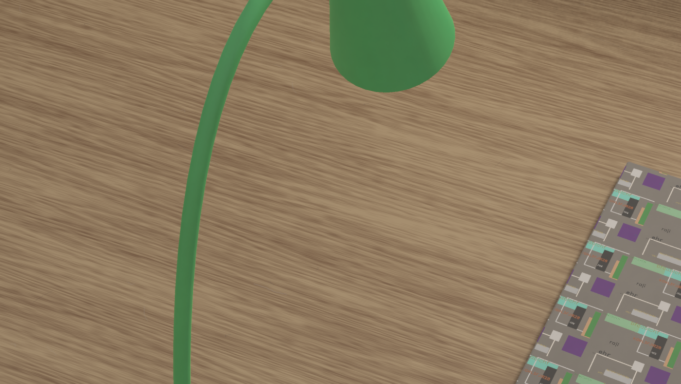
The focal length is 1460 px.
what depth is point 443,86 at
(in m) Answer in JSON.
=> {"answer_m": 1.238}
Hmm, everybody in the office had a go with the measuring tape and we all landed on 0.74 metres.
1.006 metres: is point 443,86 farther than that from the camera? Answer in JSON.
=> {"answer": false}
